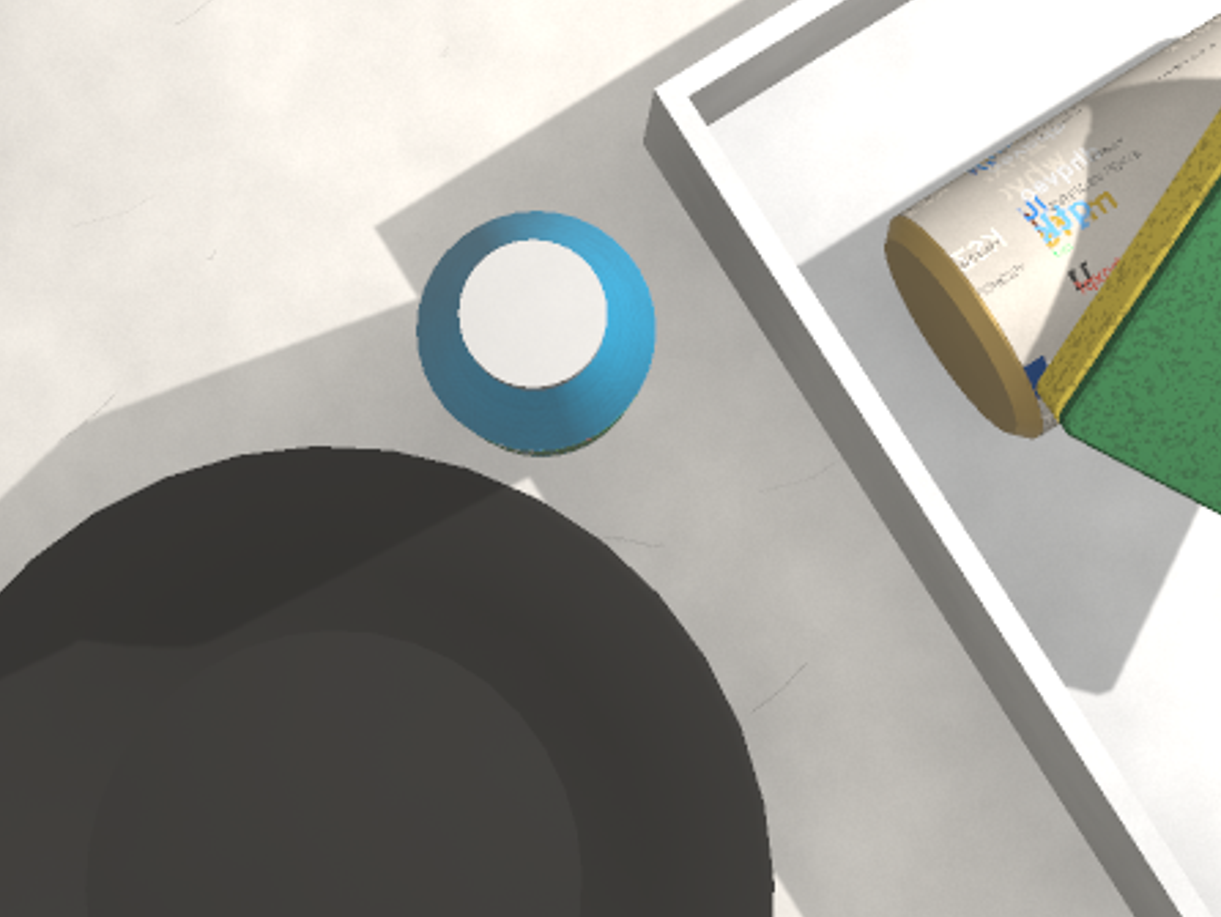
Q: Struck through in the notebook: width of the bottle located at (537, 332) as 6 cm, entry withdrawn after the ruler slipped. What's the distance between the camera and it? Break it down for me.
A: True size: about 5.2 cm
Edge pixels: (451, 246), (620, 414)
Size in pixels = sqrt((620 - 451)^2 + (414 - 246)^2) = 238 px
Focal length: about 2020 px
Depth = focal length * true size / size in pixels = 2020 * 5.2 / 238 = 44.1 cm
